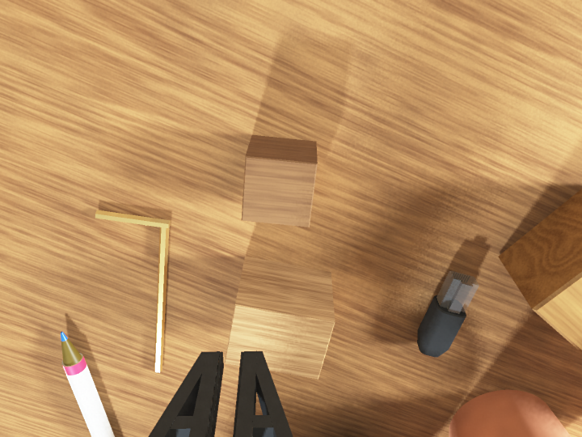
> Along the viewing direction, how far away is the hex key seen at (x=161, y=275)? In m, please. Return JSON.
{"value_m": 0.231}
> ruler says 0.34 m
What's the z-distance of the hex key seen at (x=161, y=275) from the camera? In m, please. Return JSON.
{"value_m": 0.34}
